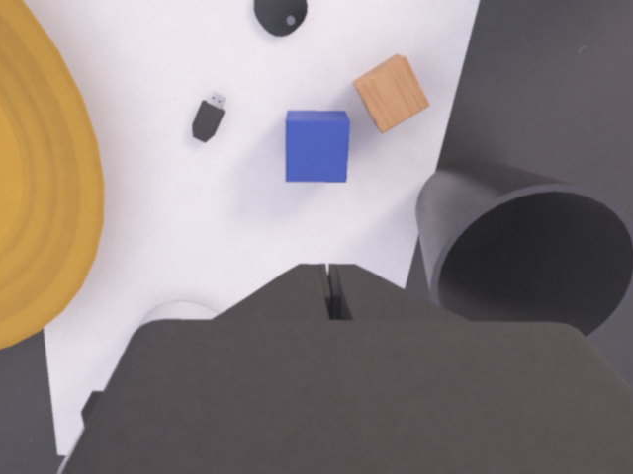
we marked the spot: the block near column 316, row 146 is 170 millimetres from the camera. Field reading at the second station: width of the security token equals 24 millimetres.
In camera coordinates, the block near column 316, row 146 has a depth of 170 millimetres.
